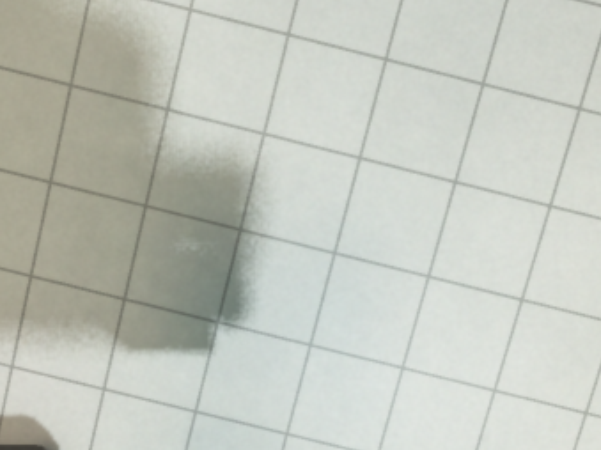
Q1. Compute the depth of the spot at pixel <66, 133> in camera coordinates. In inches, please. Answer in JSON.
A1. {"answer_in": 6.5}

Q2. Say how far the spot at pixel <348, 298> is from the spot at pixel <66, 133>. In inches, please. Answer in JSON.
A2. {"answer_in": 2.9}

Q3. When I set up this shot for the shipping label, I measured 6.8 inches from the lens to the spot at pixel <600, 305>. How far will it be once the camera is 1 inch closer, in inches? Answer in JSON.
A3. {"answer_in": 5.8}

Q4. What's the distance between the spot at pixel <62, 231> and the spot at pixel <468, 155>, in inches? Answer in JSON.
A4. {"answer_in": 3.7}

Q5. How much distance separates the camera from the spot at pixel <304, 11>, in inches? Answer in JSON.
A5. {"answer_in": 6.5}

